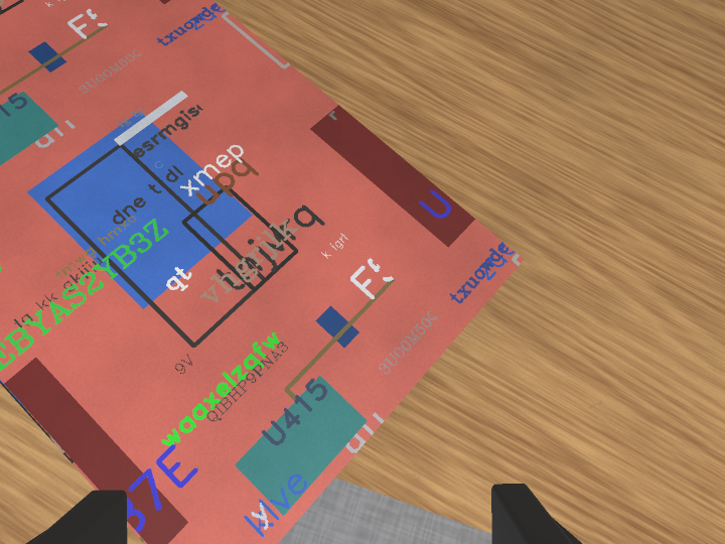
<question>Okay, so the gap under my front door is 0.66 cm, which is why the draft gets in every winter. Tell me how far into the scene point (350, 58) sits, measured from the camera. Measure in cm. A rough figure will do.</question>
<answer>26 cm</answer>
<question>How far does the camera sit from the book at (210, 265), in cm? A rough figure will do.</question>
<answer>20 cm</answer>
